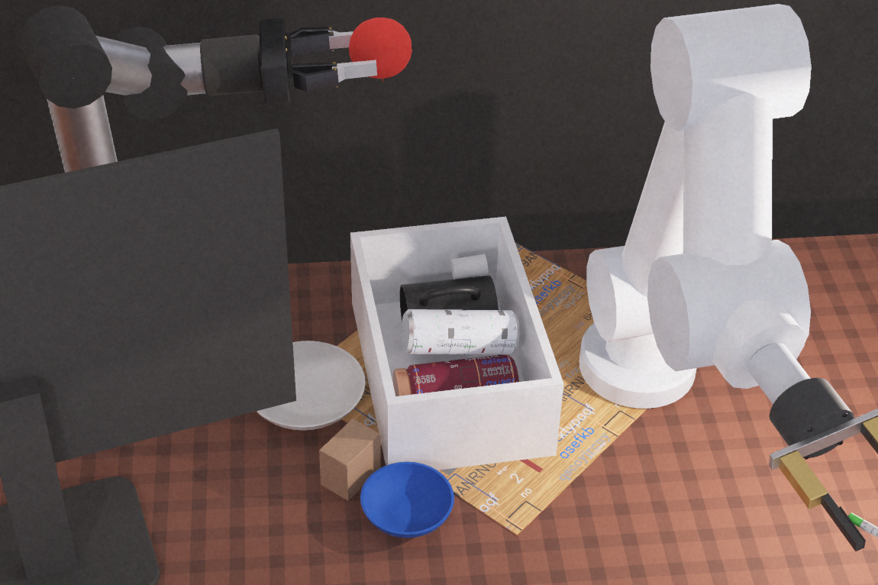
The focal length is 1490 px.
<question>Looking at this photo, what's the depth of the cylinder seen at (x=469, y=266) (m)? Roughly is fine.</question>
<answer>1.9 metres or so.</answer>
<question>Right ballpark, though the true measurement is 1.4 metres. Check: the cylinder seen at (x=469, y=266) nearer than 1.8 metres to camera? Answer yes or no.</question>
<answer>Yes.</answer>
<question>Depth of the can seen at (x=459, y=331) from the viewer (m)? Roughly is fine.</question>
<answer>It's 1.3 metres away.</answer>
